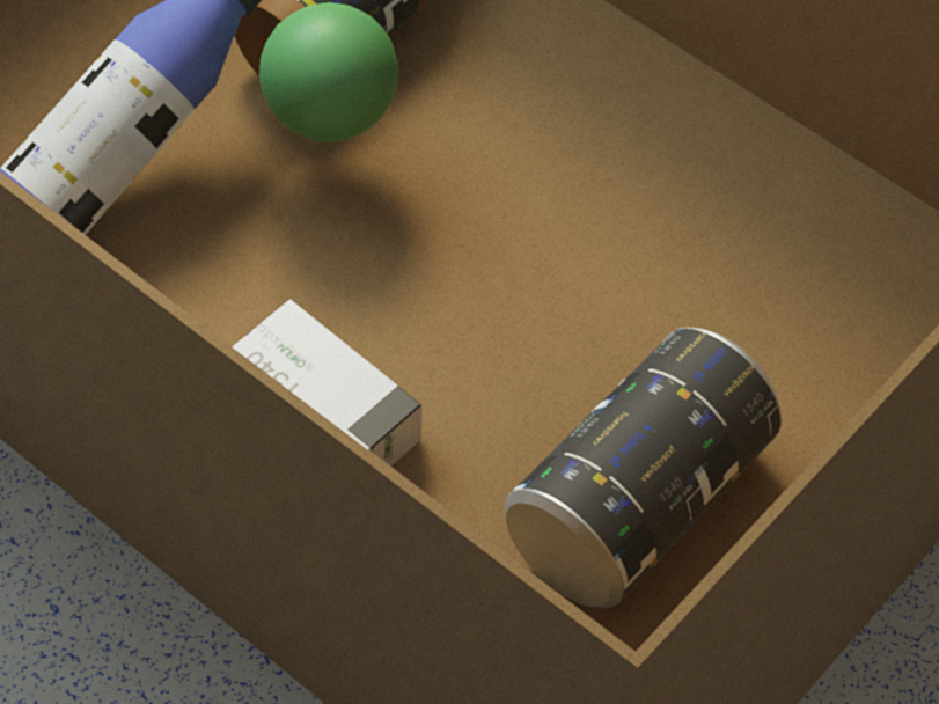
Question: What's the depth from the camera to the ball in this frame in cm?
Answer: 126.1 cm.

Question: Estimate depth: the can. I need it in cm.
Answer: 115.3 cm.

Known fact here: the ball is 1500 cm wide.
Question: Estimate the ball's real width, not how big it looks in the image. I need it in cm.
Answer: I think there's been a mix-up: it looks like 6.5 cm, not 1500 cm.

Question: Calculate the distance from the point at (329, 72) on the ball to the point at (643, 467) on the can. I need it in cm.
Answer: 24.5 cm.

